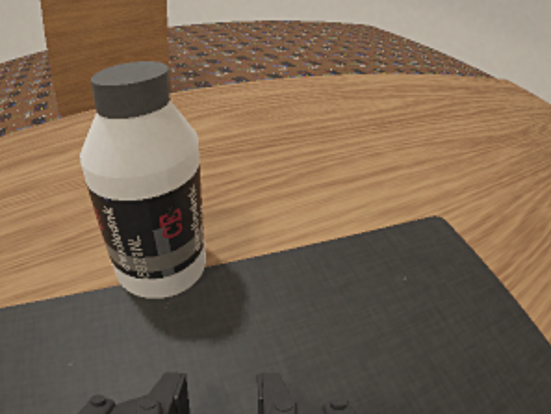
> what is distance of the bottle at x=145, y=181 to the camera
Depth: 4.8 inches.
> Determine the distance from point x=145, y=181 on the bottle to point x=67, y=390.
About 3.8 inches.
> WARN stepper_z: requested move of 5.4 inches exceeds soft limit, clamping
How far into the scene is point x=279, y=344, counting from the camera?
About 5.9 inches.
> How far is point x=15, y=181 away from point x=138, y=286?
My estimate is 6.8 inches.
